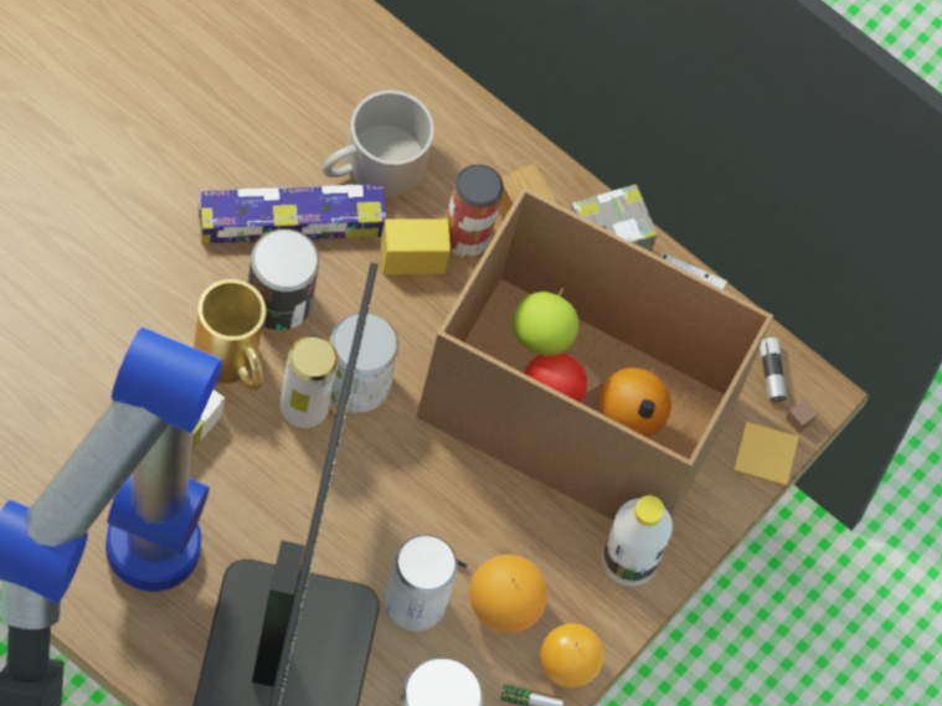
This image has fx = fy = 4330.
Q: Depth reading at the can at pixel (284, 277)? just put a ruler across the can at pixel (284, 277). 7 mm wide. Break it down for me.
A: 7 mm can't be right, so I'll go by the picture.
Physical span ≈ 7.1 cm
Edge pixels: (249, 274), (314, 285)
Span in the image = √((314 − 249)² + (285 − 274)²) = 66 px
Distance from the camera = focal length × physical span / span in the image = 4330 × 7.1 / 66 = 465.8 cm
